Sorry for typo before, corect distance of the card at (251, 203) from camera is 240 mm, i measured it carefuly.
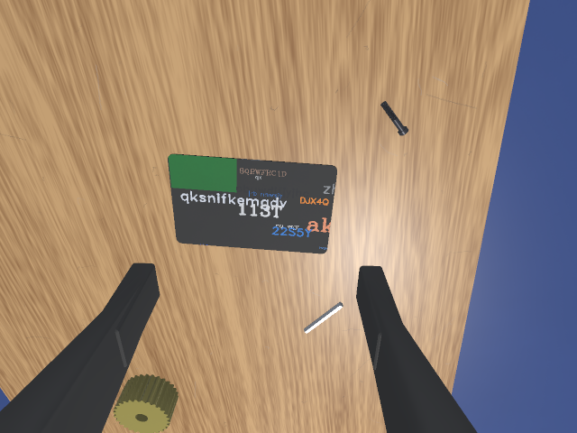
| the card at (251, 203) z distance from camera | 240 mm |
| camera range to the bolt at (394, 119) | 206 mm |
